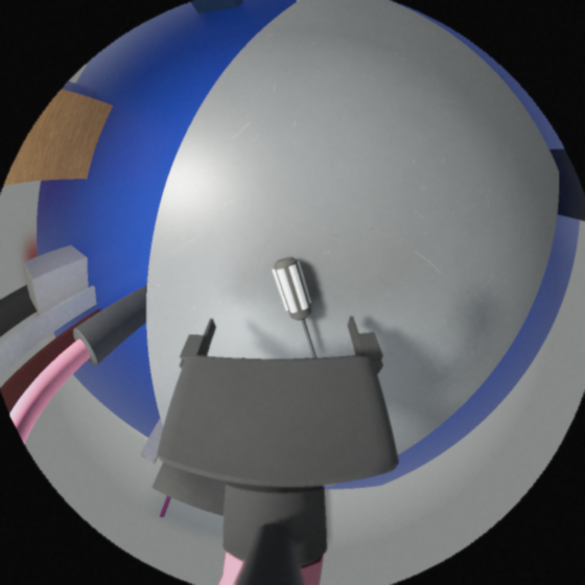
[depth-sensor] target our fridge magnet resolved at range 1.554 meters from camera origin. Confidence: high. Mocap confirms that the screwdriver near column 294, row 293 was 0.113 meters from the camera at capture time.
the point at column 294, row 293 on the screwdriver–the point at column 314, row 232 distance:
0.04 meters.
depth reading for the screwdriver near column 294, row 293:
0.113 meters.
